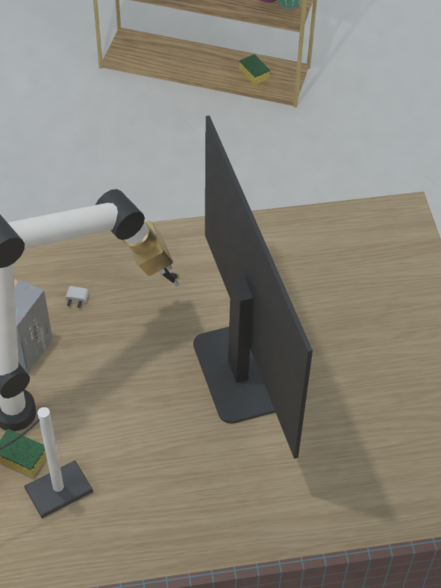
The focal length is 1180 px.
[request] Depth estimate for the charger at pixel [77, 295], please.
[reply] Close to 2.46m.
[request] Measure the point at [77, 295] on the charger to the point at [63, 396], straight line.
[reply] Straight line: 0.24m.
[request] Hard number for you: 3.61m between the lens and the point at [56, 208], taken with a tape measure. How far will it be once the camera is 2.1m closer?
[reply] It works out to 1.51m.
